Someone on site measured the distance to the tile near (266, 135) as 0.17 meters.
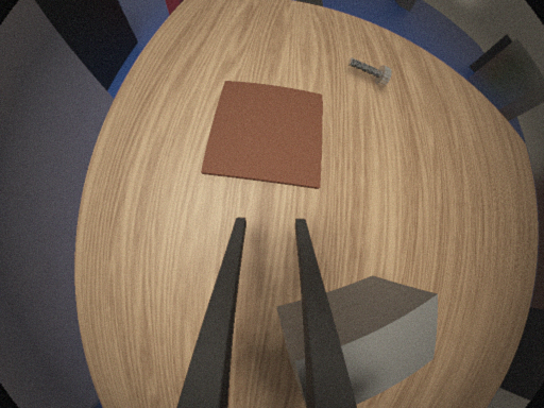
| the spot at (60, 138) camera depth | 0.331 meters |
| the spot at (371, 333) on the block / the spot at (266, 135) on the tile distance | 0.165 meters |
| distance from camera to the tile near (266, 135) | 0.17 meters |
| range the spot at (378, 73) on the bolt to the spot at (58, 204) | 0.811 meters |
